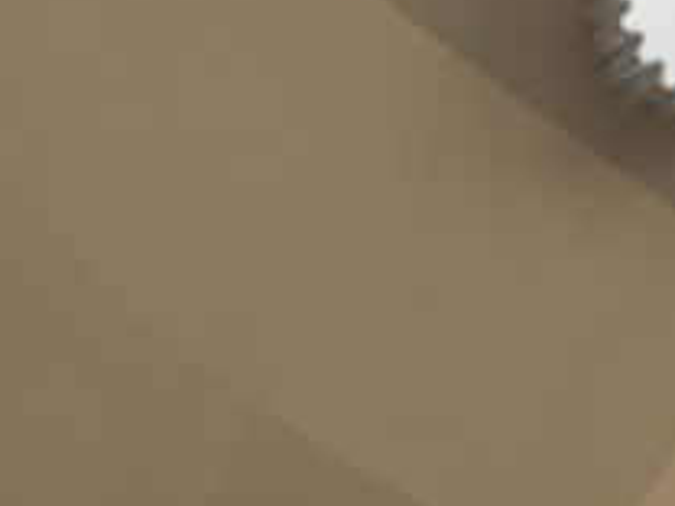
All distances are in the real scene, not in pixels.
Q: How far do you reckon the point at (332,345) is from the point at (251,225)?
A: Roughly 0.016 m
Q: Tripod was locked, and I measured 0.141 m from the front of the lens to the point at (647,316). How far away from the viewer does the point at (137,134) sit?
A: Roughly 0.138 m
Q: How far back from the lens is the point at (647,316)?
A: 0.141 m
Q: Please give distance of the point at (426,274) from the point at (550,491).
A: Roughly 0.029 m
